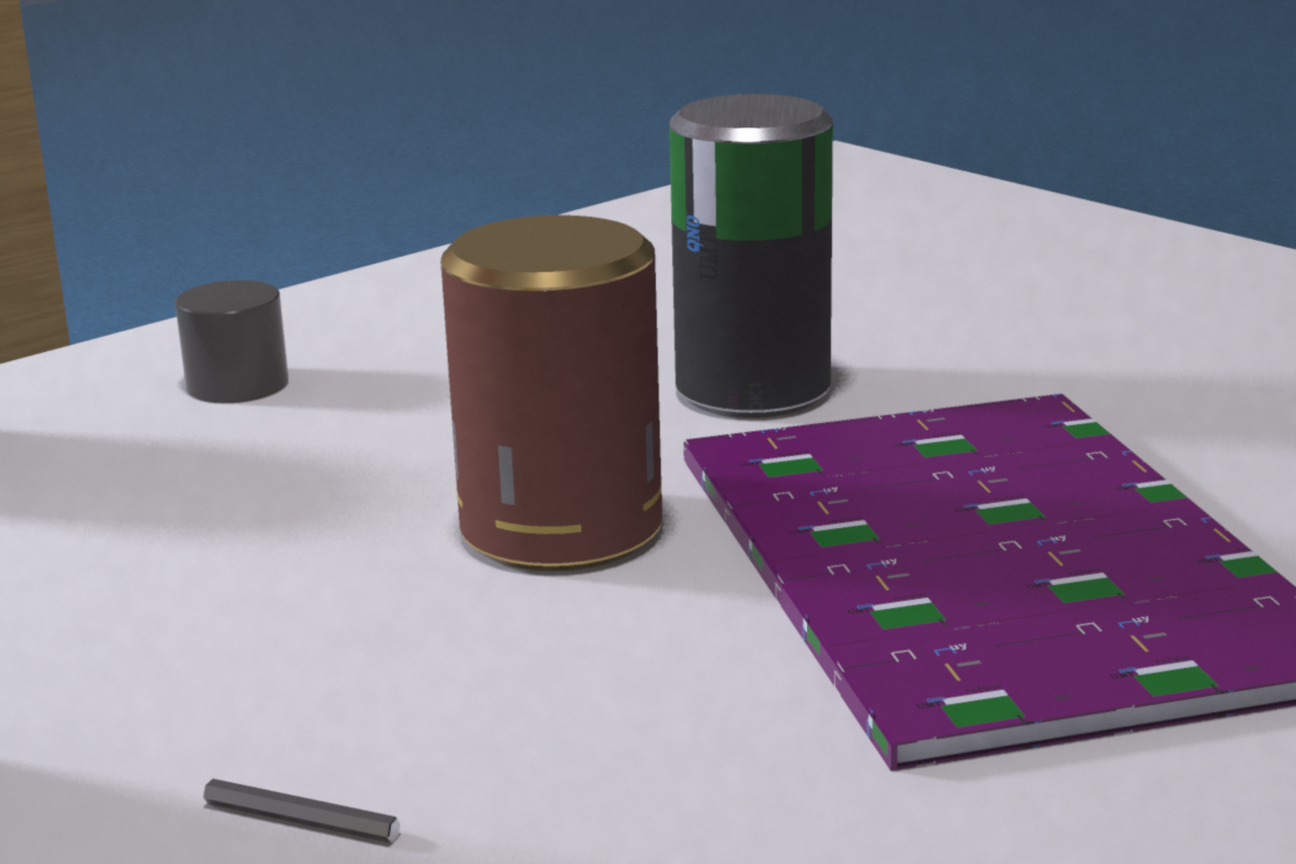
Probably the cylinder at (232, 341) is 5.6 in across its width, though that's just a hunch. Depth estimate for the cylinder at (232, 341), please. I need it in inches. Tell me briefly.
33.3 in, roughly.

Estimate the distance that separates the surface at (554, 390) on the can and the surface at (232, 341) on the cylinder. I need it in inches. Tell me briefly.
Straight line: 9 in.

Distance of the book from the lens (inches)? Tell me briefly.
Depth: 26.2 in.

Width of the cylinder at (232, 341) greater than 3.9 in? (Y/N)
N

